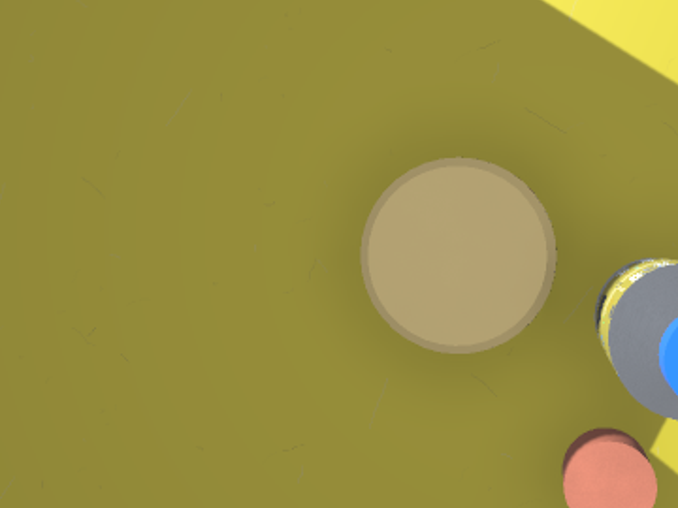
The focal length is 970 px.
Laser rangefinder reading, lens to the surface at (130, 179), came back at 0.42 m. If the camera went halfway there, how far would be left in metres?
That would be 0.21 m.

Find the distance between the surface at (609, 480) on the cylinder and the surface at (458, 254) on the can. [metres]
Straight line: 0.103 m.

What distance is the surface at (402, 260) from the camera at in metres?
The camera is 0.365 m from the surface at (402, 260).

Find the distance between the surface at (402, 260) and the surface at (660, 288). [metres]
Straight line: 0.114 m.

